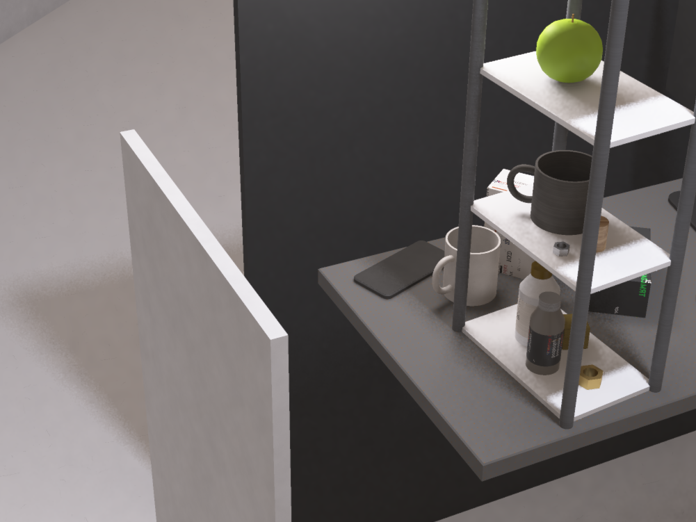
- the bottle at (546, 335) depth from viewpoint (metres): 1.75
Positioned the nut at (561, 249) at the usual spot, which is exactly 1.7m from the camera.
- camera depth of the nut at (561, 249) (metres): 1.7
